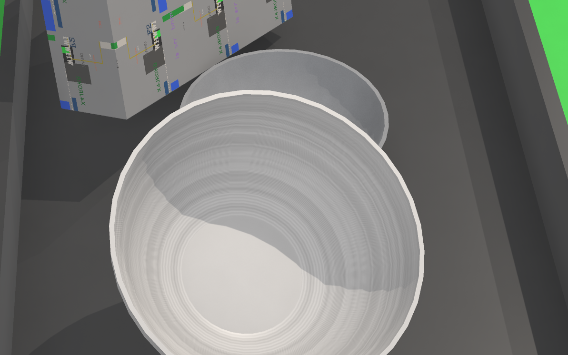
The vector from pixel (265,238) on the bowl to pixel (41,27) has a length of 34 centimeters.
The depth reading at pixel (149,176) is 93.3 centimeters.
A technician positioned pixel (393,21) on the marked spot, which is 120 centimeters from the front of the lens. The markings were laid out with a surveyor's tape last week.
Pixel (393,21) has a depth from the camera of 120 centimeters.
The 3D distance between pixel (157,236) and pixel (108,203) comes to 12.9 centimeters.
